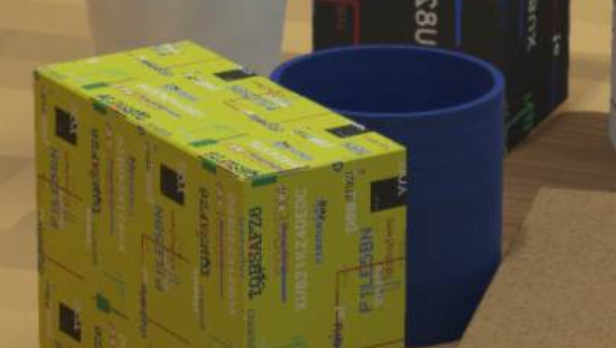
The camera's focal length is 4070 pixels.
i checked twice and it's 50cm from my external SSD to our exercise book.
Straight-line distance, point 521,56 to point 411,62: 14cm.
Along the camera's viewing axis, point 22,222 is 138cm out.
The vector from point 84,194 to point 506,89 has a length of 27cm.
